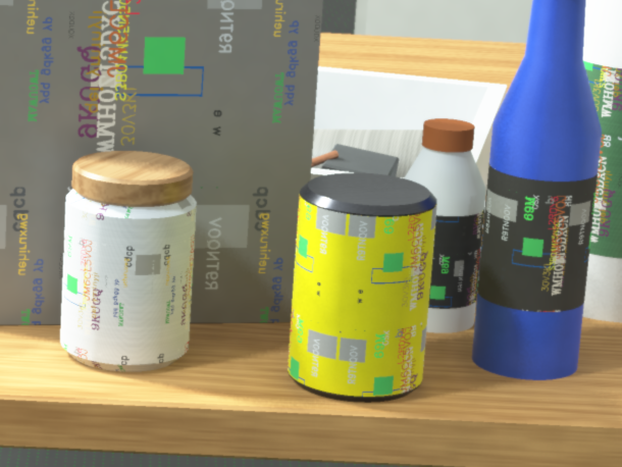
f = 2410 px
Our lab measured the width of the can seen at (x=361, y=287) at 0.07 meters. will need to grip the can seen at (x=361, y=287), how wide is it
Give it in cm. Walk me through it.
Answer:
True span ≈ 7.0 cm (from the question)
There's nothing to calculate: the width is 7.0 cm.
